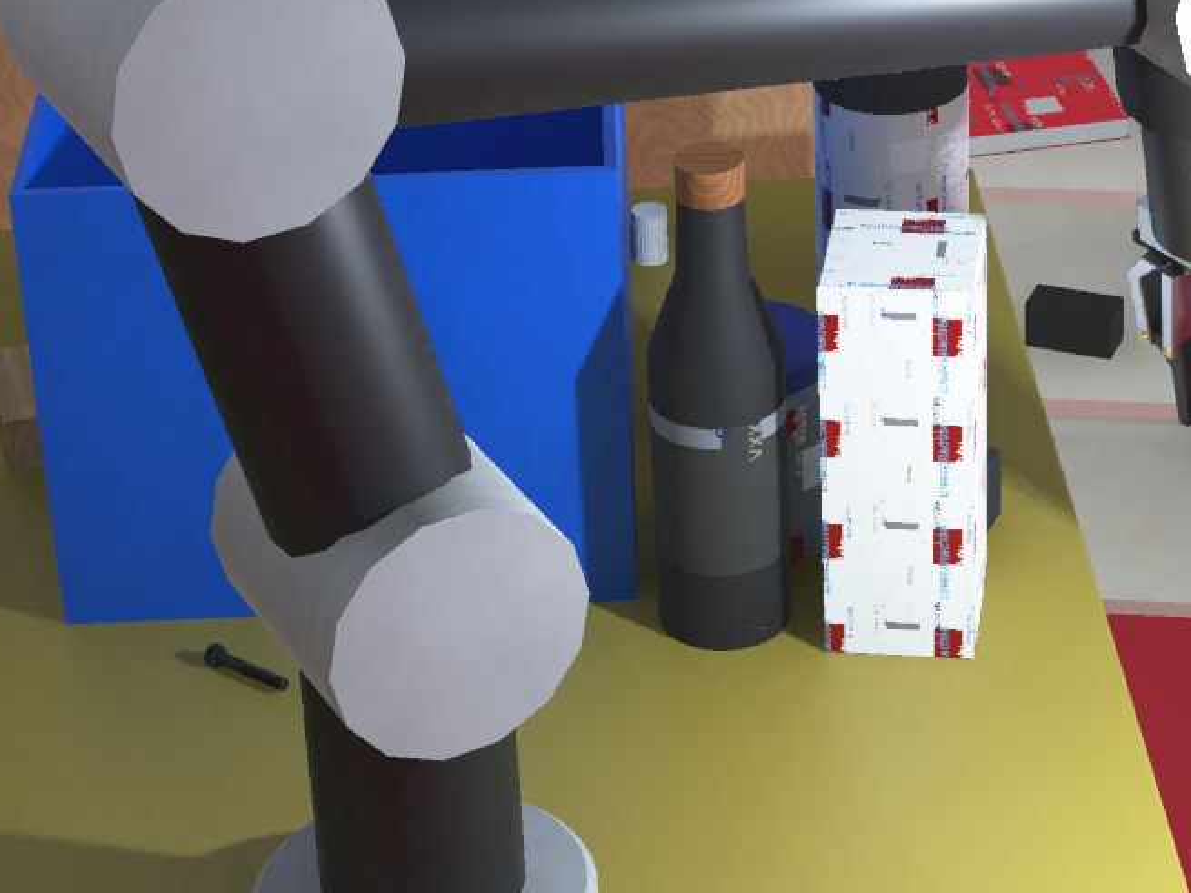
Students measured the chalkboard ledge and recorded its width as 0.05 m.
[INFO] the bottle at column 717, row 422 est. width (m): 0.06
